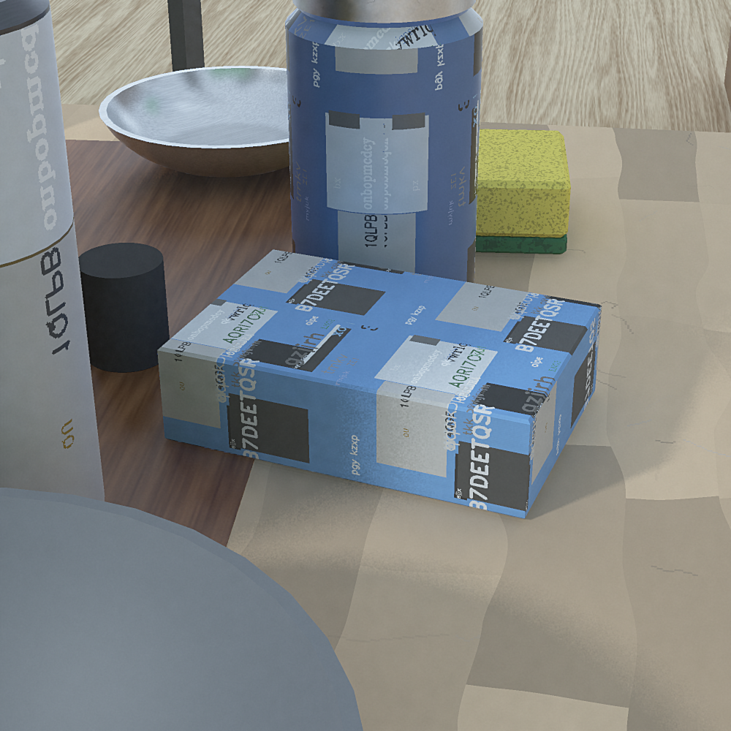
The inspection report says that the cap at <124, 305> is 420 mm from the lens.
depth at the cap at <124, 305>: 420 mm
